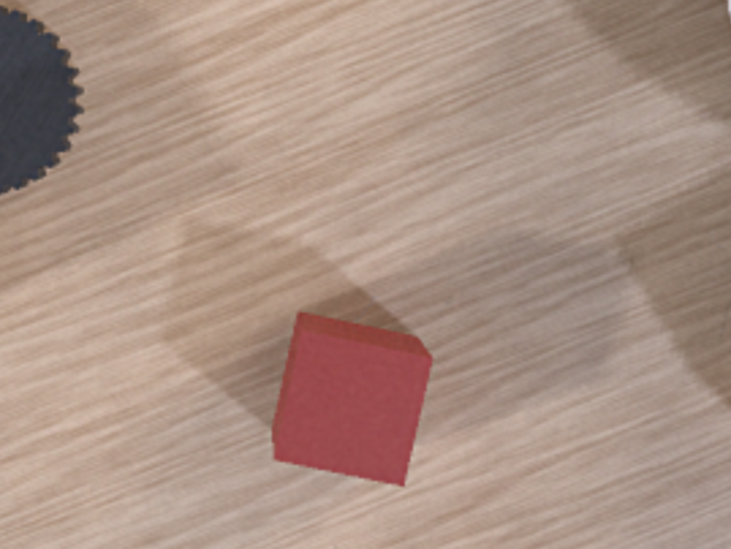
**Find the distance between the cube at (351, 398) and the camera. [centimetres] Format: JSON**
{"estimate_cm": 36.3}

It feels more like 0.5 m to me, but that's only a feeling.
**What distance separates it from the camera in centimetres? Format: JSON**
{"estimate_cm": 36.3}

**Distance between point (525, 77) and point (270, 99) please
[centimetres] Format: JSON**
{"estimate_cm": 6.8}

